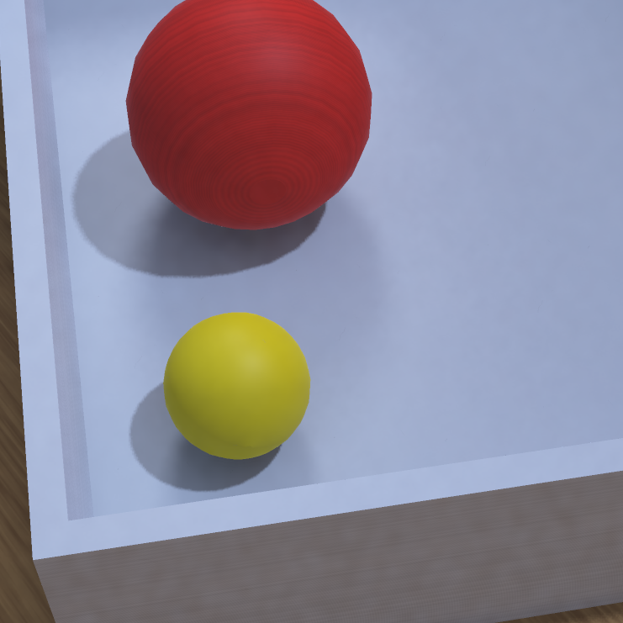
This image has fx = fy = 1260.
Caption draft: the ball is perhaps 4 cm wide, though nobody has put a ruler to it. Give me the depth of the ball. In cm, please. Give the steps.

Physical size ≈ 3.9 cm
Opposite edges: (185, 437), (288, 334)
Apparent size = √((288 - 185)² + (437 - 334)²) = 146 px
Depth = focal length · physical size / apparent size = 1260 · 3.9 / 146 = 33.7 cm
